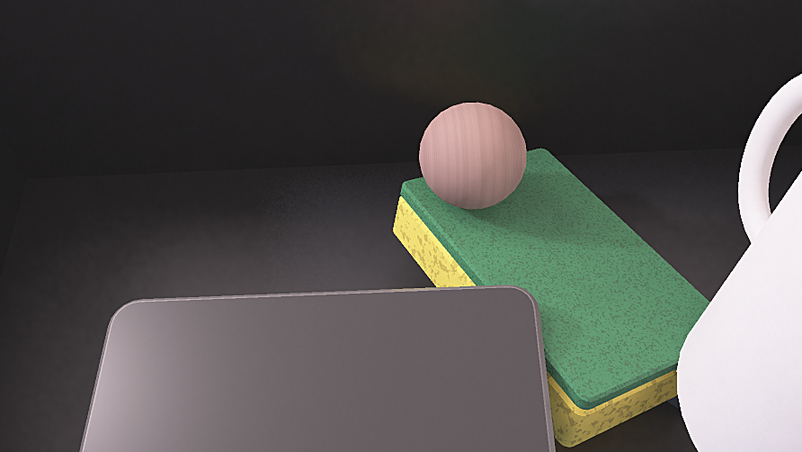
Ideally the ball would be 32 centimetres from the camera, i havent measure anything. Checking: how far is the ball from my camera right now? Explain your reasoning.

True size ≈ 3.9 cm
Endpoints: (419, 156), (526, 156)
Apparent size = 526 - 419 = 107 px
Focal length ≈ 850 px
Distance = focal length * true size / apparent size = 850 * 3.9 / 107 = 31.0 cm
